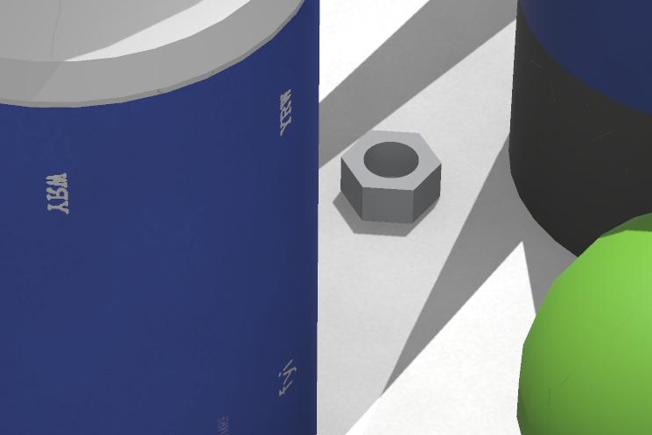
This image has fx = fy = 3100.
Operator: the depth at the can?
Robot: 434 millimeters
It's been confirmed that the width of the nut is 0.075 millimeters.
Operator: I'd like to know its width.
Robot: It looks closer to 18 millimeters, so I'd double-check that 0.075 millimeters.
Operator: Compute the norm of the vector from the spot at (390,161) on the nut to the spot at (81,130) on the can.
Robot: 150 millimeters
